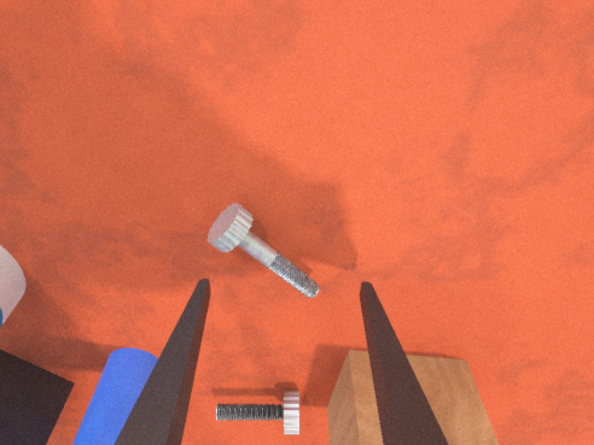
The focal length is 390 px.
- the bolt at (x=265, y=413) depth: 17.7 centimeters
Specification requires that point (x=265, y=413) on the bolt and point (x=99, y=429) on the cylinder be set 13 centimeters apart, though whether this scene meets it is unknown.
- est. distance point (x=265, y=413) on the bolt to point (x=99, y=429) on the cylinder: 7.1 centimeters
